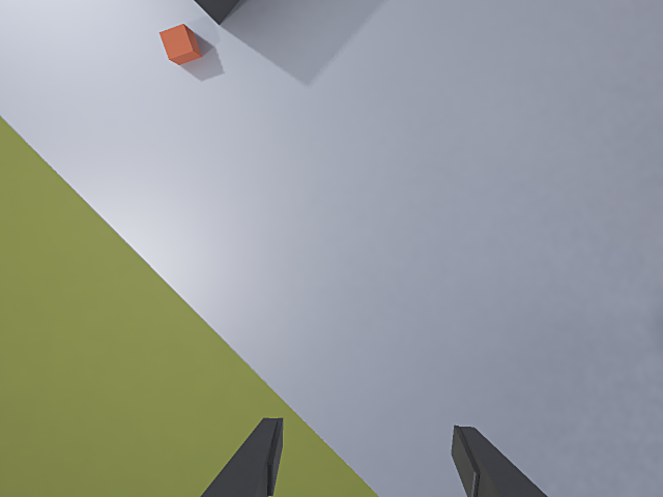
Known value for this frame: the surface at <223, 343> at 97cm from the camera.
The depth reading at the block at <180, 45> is 31cm.
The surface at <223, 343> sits 97cm from the camera.
